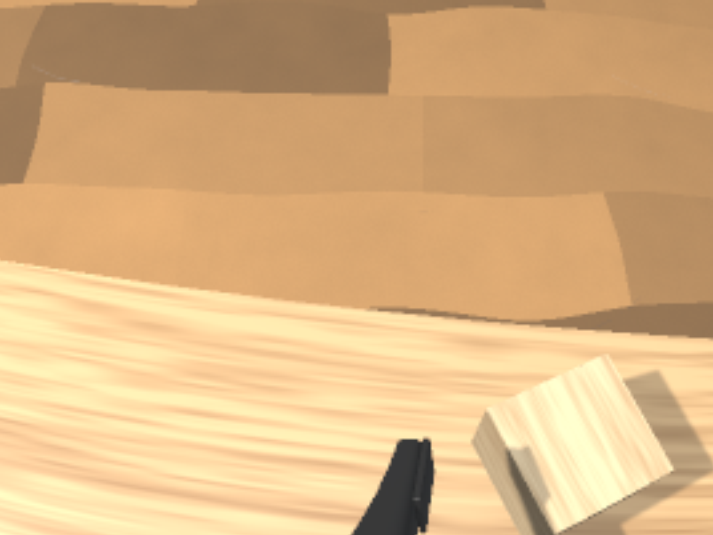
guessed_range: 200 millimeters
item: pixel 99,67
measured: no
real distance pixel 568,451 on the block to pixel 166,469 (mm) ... 118
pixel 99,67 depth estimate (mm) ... 298
